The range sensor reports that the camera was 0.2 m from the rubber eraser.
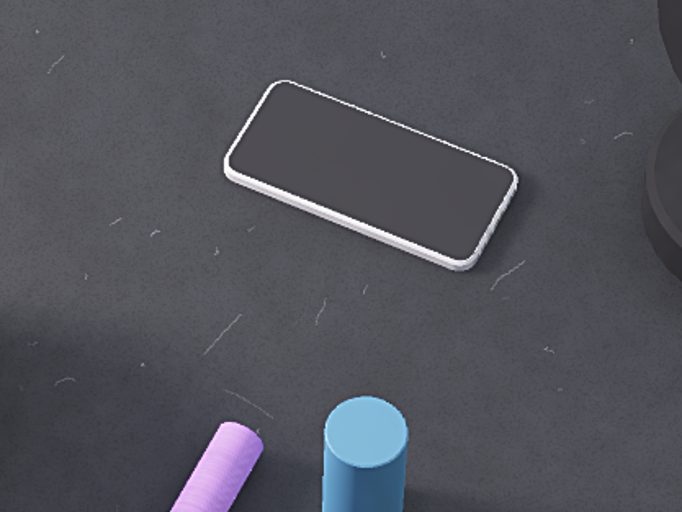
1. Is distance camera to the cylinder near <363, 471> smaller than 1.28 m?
no
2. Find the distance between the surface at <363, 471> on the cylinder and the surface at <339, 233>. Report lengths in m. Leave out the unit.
0.21
